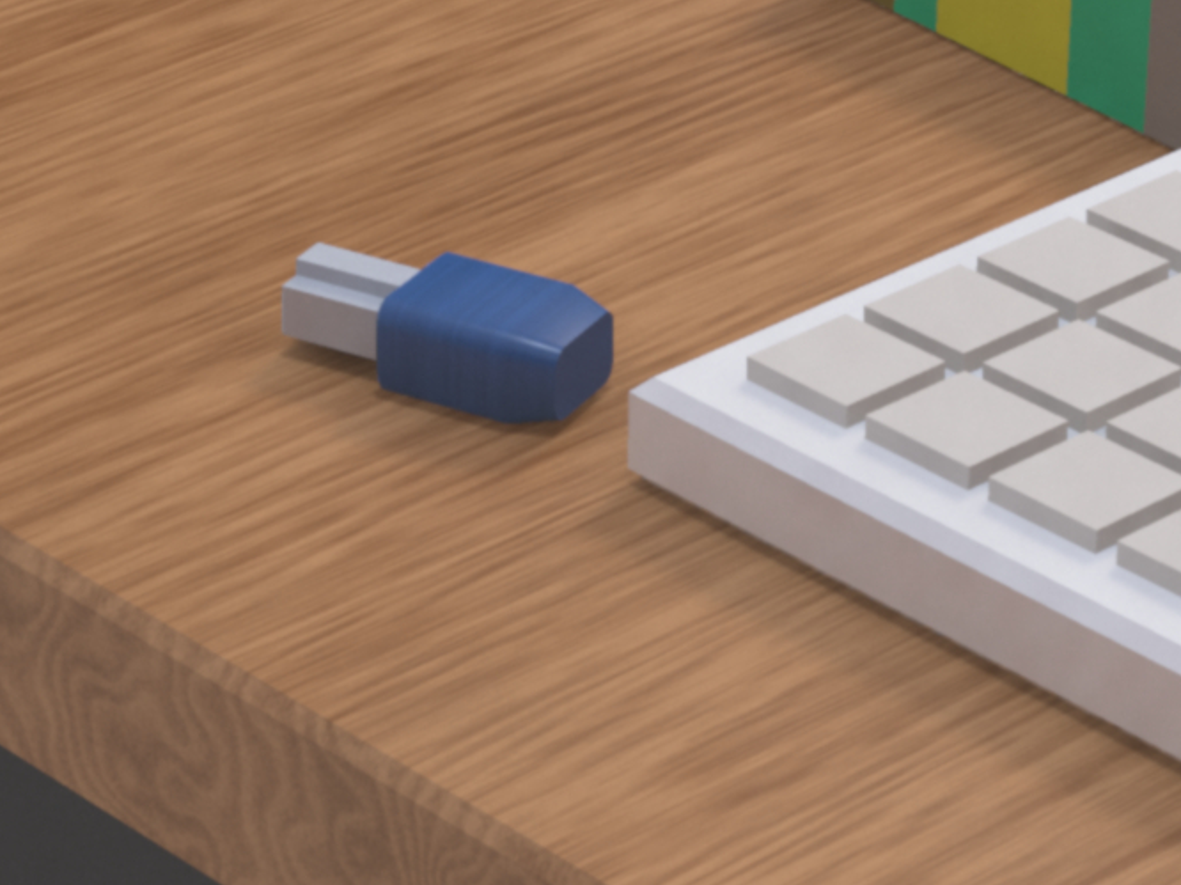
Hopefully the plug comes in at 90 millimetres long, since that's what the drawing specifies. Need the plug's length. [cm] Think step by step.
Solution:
Depth: about 69.3 cm
Endpoints: (282, 286), (610, 372)
Apparent span = sqrt((610 - 282)^2 + (372 - 286)^2) = 339 px
Focal length: about 5810 px
Physical span = depth * apparent span / focal length = 69.3 * 339 / 5810 = 4.0 cm
